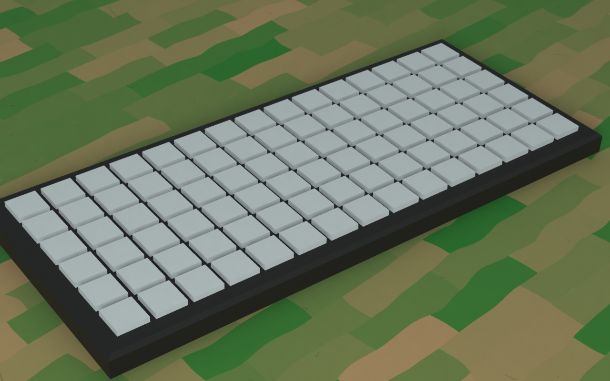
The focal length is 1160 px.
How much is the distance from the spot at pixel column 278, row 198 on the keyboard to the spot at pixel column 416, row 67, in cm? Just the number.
15.2
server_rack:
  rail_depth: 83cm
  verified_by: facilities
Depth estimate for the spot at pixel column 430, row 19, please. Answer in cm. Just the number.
75.8
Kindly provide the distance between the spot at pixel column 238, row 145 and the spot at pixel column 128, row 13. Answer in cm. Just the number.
19.4
